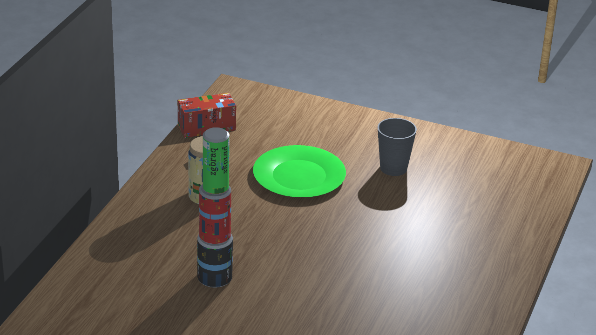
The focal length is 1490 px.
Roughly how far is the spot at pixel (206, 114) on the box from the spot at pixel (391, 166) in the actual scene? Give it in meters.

0.47

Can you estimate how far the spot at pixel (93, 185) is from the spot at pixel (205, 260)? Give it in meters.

1.04

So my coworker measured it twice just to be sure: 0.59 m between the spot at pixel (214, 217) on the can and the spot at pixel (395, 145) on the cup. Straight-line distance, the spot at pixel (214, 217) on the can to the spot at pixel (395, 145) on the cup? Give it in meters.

0.59

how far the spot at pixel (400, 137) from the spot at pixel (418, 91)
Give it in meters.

1.53

